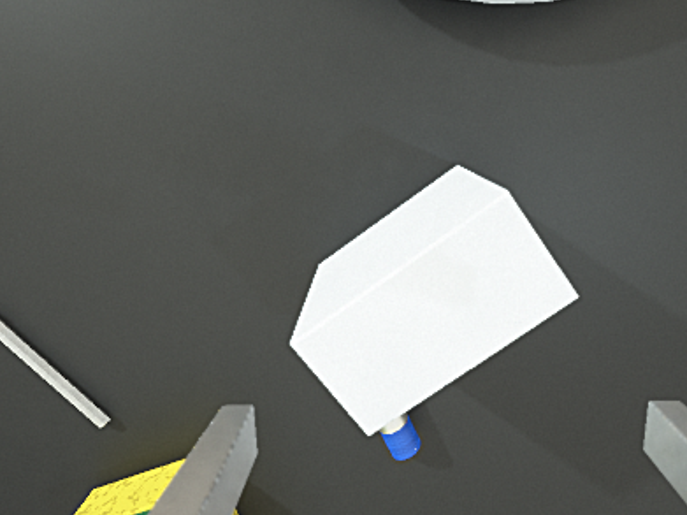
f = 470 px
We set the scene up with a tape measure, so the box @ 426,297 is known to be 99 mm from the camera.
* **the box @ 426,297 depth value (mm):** 99
